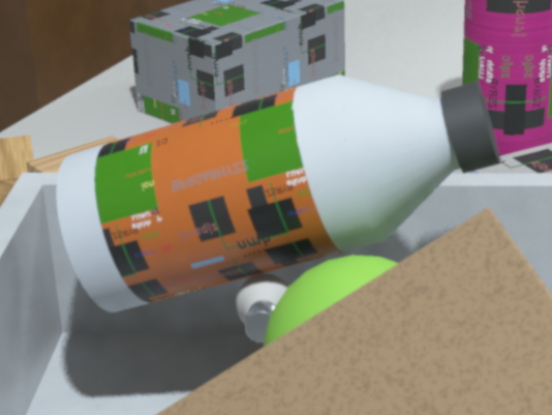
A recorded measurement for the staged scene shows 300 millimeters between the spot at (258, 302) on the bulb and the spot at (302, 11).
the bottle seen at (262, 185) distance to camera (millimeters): 350
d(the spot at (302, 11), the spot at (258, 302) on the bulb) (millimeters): 300
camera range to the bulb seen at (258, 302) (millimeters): 364
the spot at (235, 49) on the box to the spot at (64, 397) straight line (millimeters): 240
